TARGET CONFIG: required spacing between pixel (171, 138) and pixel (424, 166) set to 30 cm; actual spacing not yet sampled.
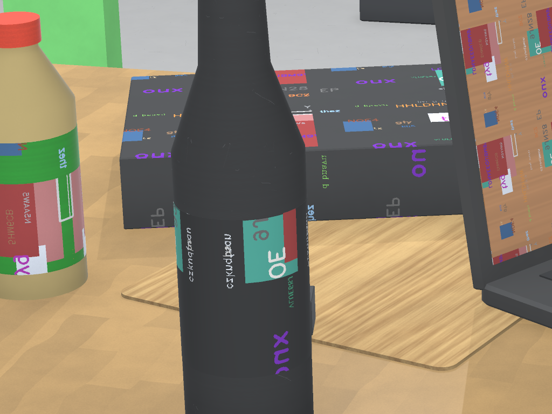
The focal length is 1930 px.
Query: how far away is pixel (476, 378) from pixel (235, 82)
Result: 21.6 cm
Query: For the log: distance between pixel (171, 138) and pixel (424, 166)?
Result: 15.7 cm
